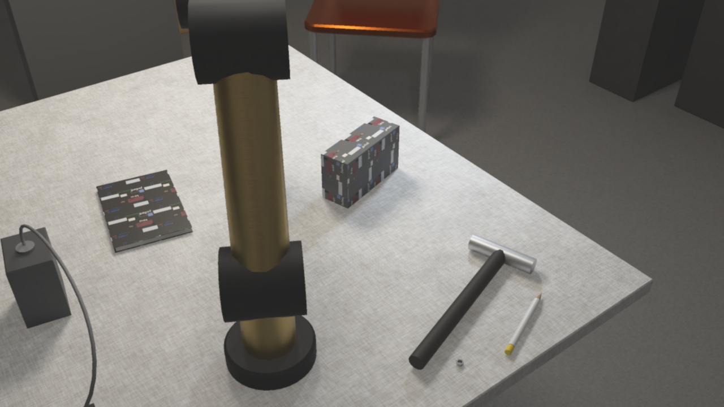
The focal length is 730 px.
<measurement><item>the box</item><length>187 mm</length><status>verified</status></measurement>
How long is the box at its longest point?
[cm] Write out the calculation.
True span = 18.7 cm, as given
Answer: 18.7 cm
